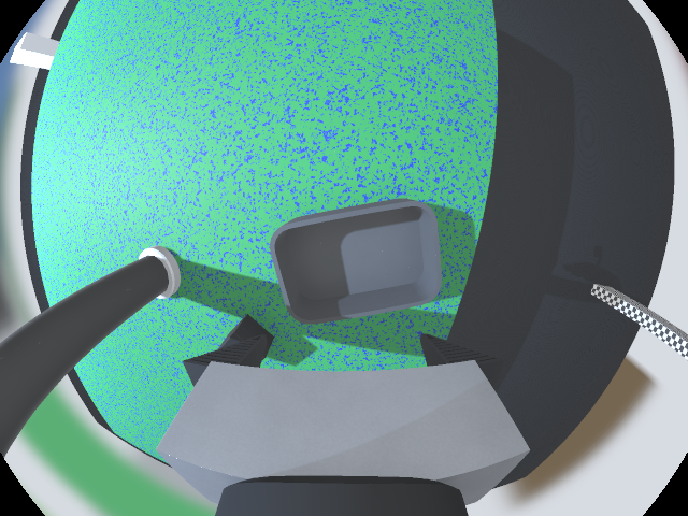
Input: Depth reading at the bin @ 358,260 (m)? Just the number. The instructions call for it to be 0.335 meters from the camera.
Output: 0.328
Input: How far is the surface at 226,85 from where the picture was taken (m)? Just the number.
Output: 0.259
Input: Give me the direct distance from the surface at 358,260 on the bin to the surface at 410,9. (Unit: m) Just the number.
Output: 0.396
